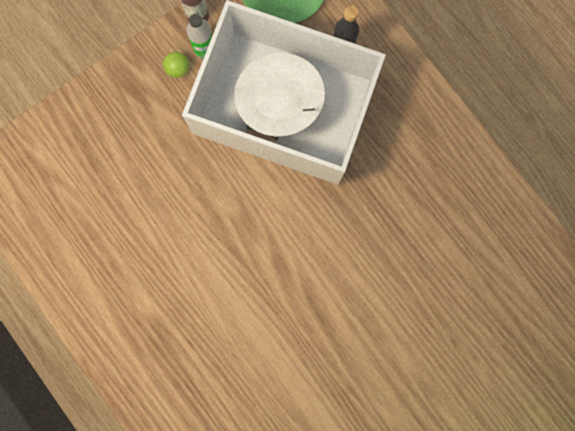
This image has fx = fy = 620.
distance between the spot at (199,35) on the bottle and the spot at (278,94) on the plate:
0.24 m.
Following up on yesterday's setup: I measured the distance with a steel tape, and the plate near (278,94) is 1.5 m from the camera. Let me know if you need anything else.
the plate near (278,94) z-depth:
1.5 m.
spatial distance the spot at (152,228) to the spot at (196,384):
0.4 m.
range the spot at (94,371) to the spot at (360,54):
0.99 m.
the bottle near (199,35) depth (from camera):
1.47 m.
